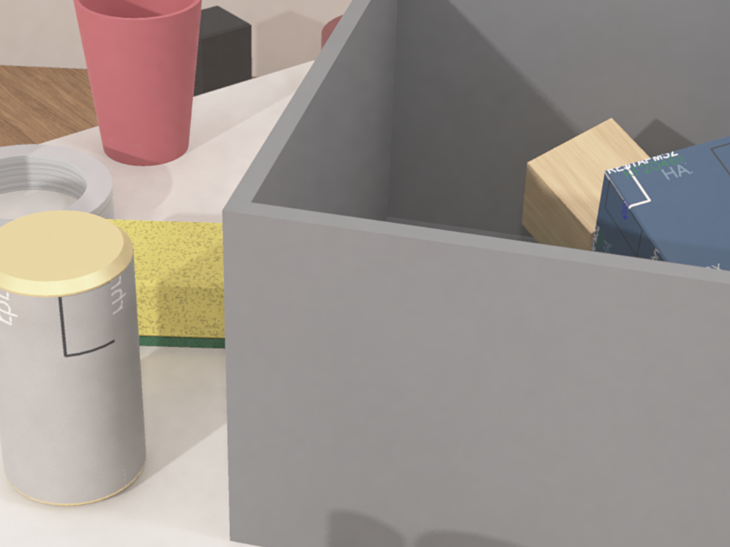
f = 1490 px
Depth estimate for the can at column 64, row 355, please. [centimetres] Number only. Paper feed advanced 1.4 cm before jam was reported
62.4
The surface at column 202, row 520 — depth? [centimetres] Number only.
66.9
